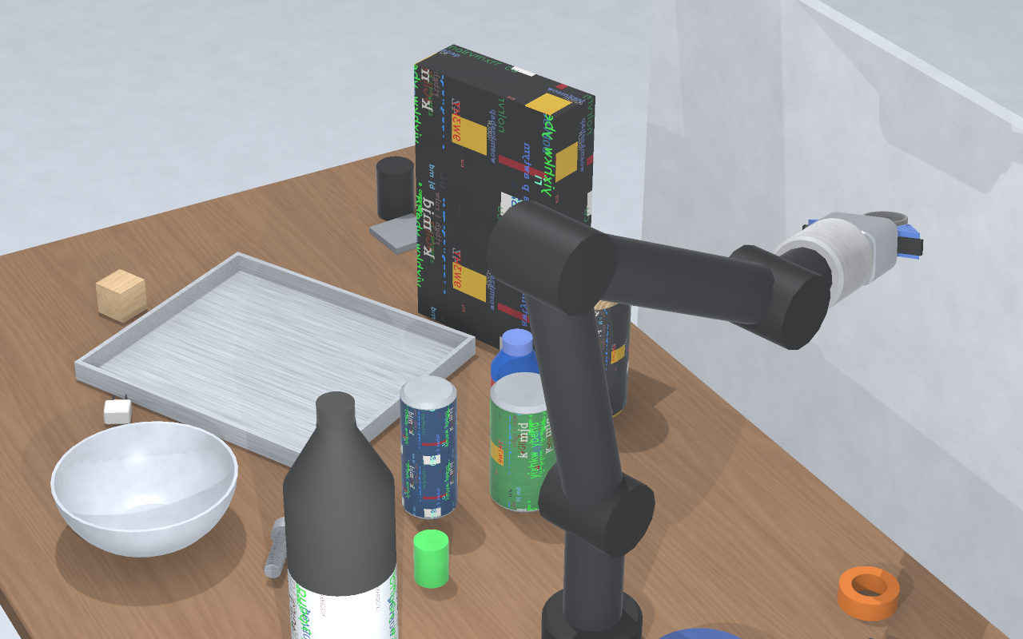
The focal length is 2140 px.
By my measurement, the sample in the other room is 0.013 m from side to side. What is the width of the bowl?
0.17 m.
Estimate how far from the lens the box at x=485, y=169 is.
2.17 m.
